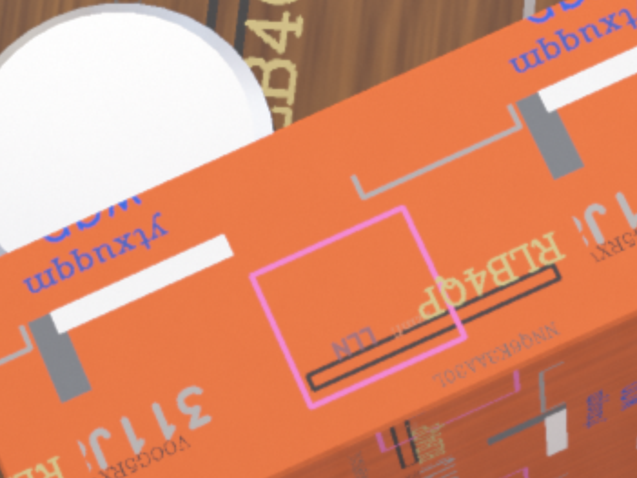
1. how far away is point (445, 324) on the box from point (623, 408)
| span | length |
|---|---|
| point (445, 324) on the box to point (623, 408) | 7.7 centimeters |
Based on your figure, 7.7 centimeters.
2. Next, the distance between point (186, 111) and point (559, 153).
I get 14.1 centimeters.
